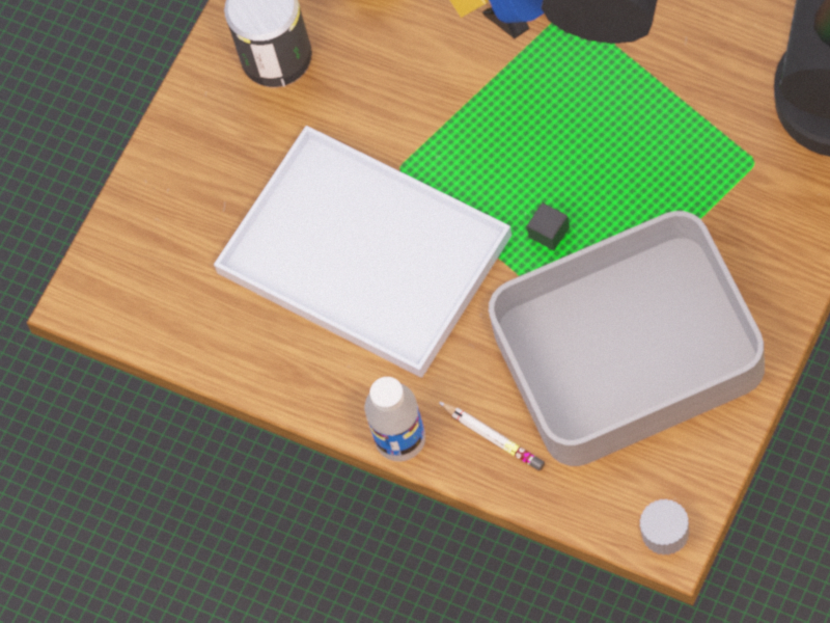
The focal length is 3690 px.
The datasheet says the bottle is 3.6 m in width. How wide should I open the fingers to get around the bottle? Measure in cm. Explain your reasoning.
3.6 m can't be right, so I'll go by the picture.
Depth ≈ 349.8 cm
Edges: (370, 426), (418, 411)
Apparent size = √((418 − 370)² + (426 − 411)²) = 50 px
Real size = depth × apparent size ÷ focal length = 349.8 × 50 ÷ 3690 = 4.7 cm
